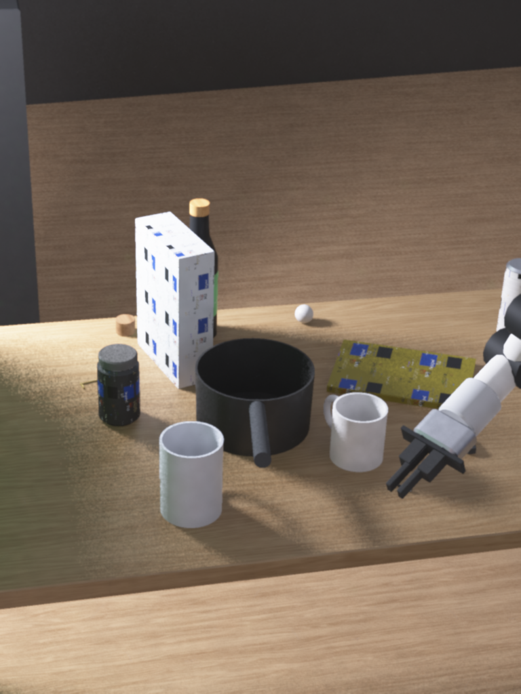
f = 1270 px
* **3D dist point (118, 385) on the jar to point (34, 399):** 17cm.
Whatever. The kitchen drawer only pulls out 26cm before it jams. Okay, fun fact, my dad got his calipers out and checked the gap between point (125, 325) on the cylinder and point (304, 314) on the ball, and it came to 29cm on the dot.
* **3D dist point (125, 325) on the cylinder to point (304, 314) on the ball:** 29cm.
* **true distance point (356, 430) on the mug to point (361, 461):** 5cm.
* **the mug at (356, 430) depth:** 170cm.
